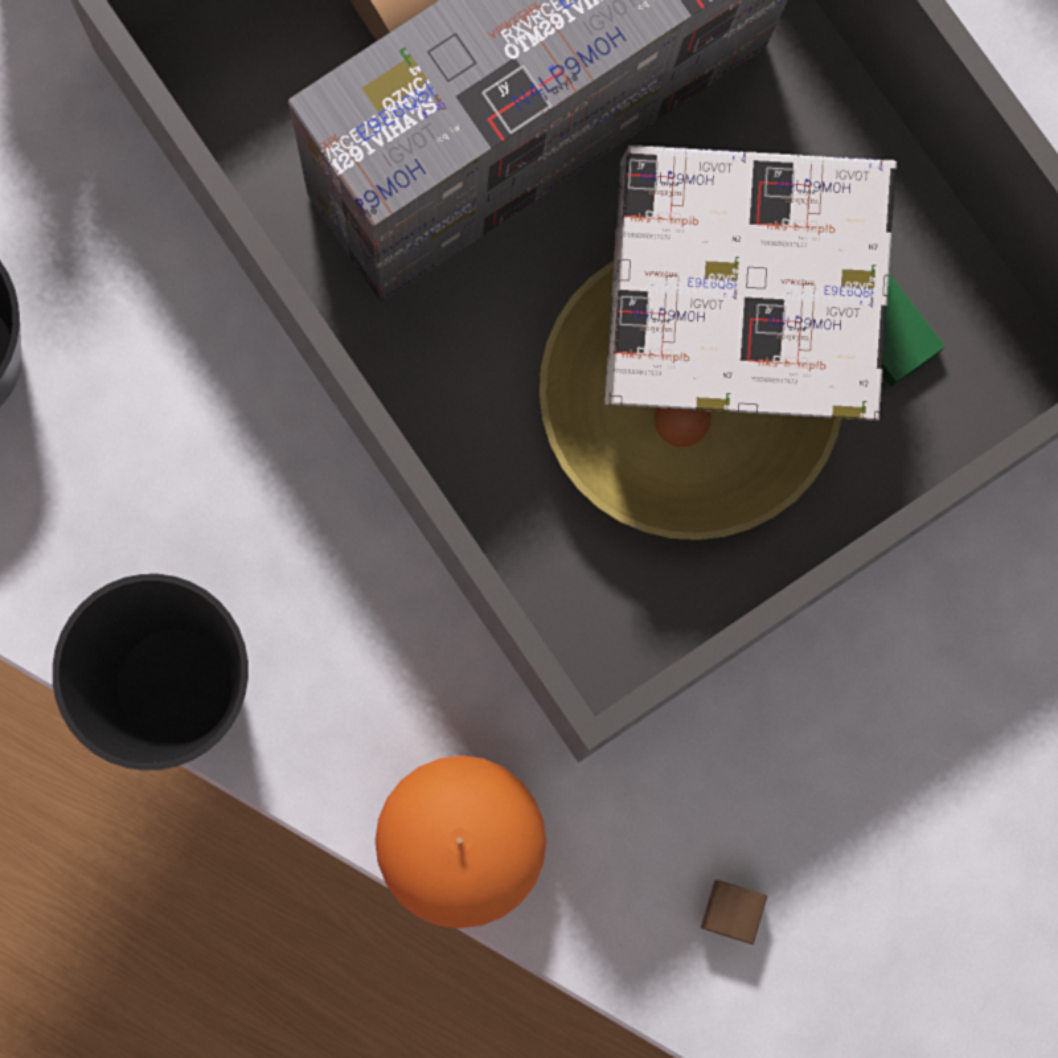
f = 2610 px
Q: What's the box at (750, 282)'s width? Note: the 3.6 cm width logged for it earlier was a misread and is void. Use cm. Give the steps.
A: Distance from the camera ≈ 107.5 cm
Edges: (614, 274), (886, 291)
Apparent size = √((886 - 614)² + (291 - 274)²) = 273 px
True size = distance from the camera · apparent size / focal length = 107.5 · 273 / 2610 = 11.2 cm
